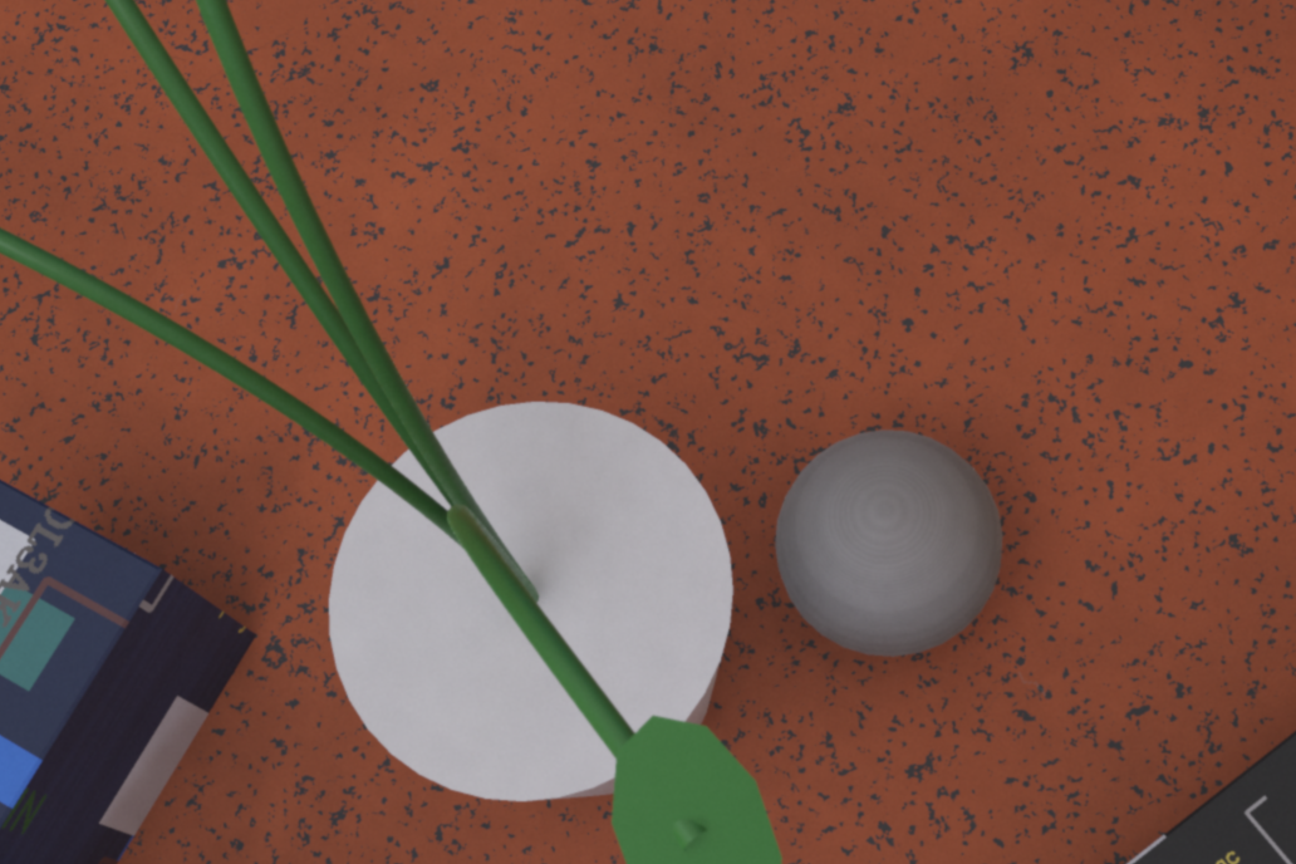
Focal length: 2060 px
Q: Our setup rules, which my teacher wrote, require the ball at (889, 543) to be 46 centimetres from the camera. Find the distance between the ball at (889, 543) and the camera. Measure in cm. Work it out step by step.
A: Physical size ≈ 5.5 cm
Edges: (809, 464), (969, 623)
Size in the image = √((969 - 809)² + (623 - 464)²) = 226 px
Distance from the camera = focal length × physical size / size in the image = 2060 × 5.5 / 226 = 50.1 cm
